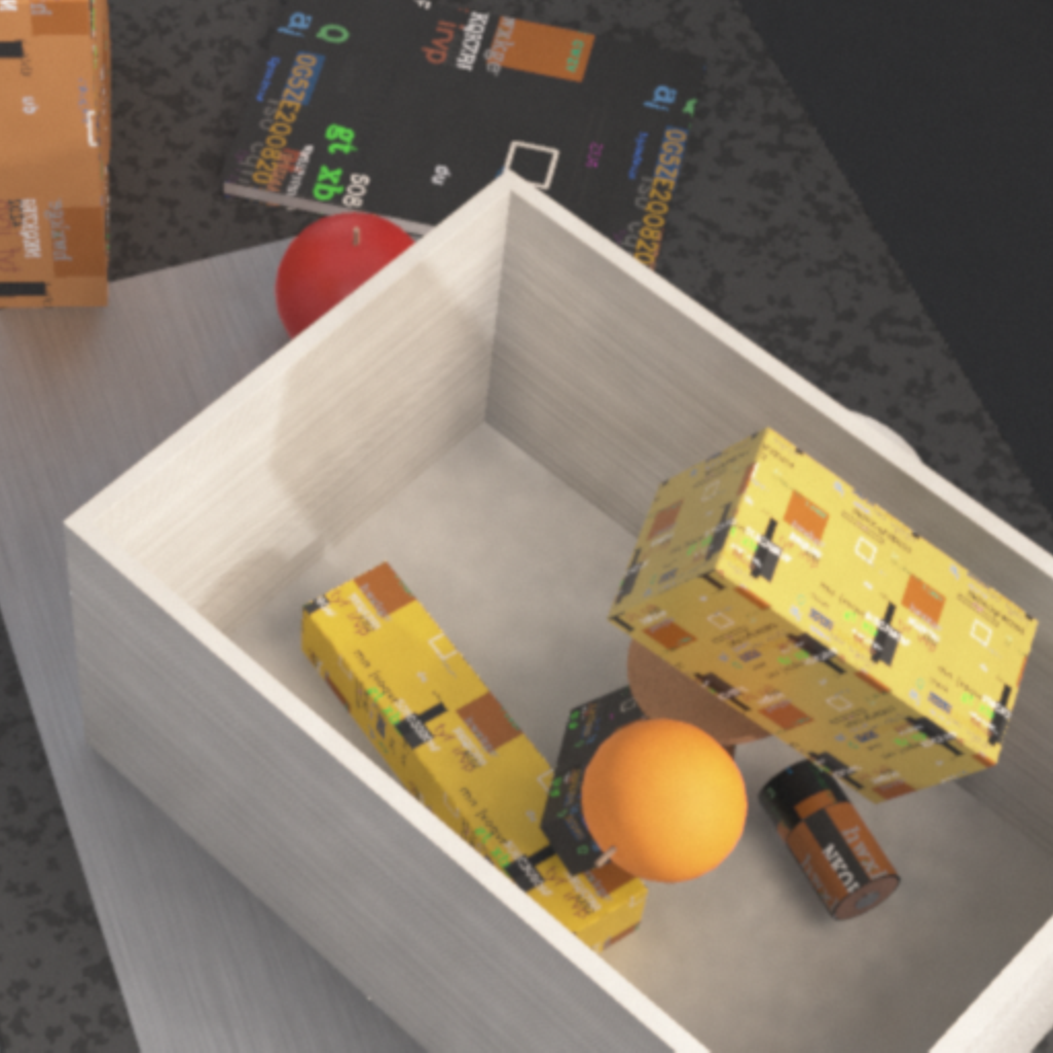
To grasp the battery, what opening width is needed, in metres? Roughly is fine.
Approximately 0.03 metres.
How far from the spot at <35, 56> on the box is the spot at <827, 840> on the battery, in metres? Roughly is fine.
Just about 0.48 metres.
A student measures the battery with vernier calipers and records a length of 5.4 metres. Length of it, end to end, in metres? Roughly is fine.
I think there's been a mix-up: it looks like 0.07 metres, not 5.4 metres.
